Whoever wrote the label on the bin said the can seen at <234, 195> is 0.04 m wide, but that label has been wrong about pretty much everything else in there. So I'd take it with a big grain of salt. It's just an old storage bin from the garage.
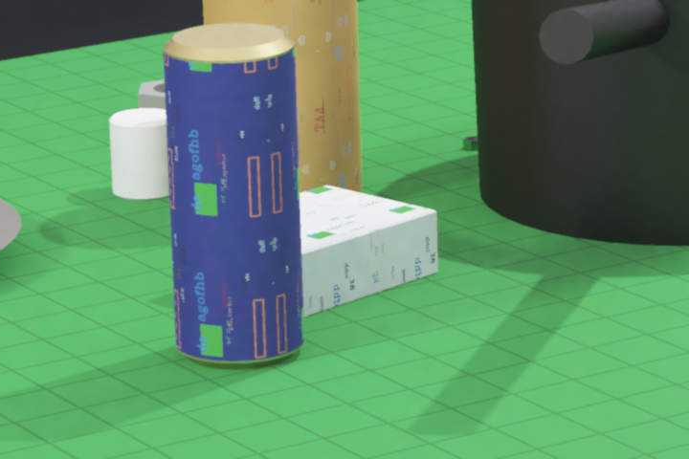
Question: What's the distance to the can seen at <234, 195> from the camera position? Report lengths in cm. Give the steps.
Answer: True size ≈ 5.3 cm
Edges: (169, 199), (299, 193)
Apparent size = sqrt((299 - 169)^2 + (199 - 193)^2) = 130 px
Focal length ≈ 3640 px
Distance from the camera = focal length * true size / apparent size = 3640 * 5.3 / 130 = 148.4 cm
